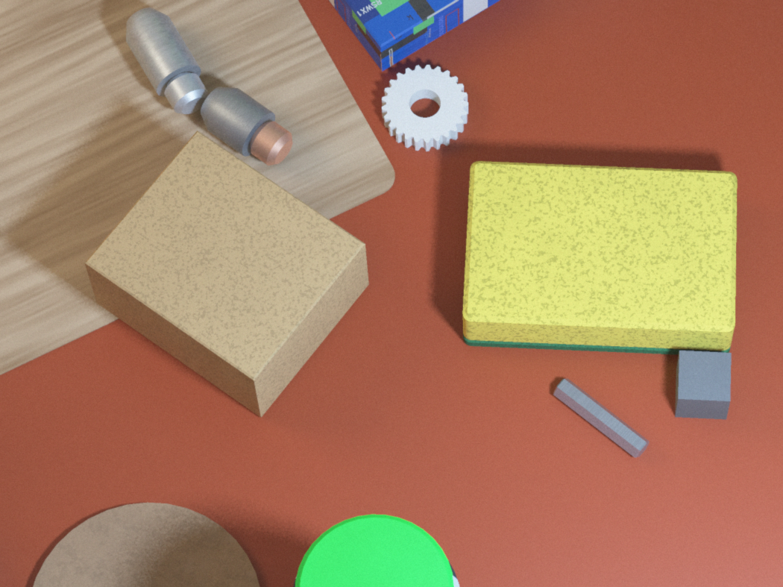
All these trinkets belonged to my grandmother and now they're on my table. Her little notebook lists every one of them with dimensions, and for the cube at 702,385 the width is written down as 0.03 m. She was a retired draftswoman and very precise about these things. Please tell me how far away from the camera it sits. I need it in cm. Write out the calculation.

Physical size ≈ 3.0 cm (from the question)
Edge pixels: (675, 383), (730, 386)
Apparent size = √((730 − 675)² + (386 − 383)²) = 55 px
Focal length ≈ 3020 px
Distance = focal length × physical size ÷ apparent size = 3020 × 3.0 ÷ 55 = 164.7 cm
